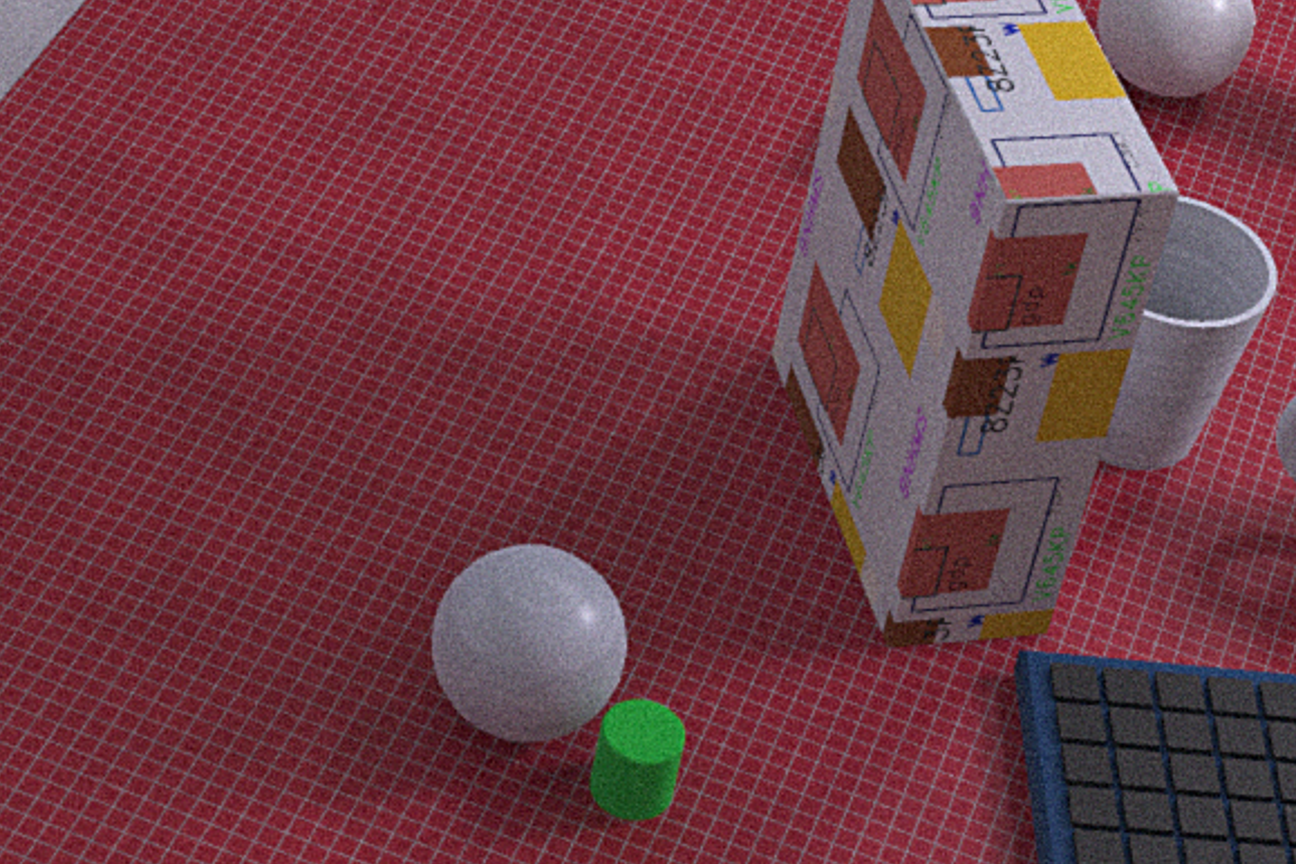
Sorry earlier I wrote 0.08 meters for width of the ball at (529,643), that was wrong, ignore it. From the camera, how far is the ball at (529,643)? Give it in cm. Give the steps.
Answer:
Physical span ≈ 6.5 cm
Edges: (433, 643), (625, 643)
Apparent span = 625 - 433 = 192 px
Focal length ≈ 3740 px
Distance = focal length · physical span / apparent span = 3740 · 6.5 / 192 = 126.6 cm
